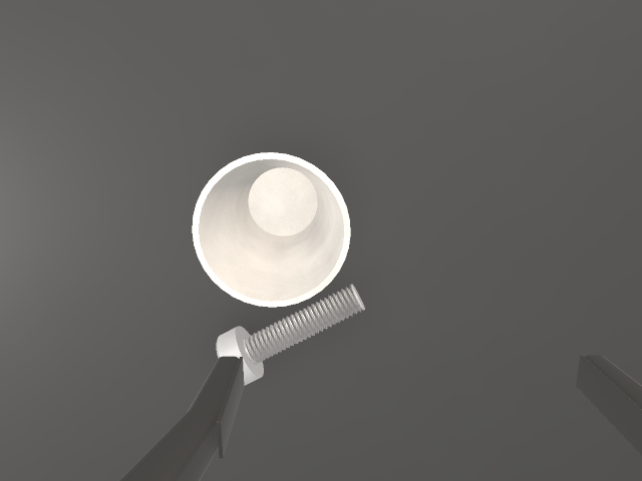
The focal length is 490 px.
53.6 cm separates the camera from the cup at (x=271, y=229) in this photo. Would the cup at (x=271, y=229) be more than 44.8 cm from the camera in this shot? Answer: yes
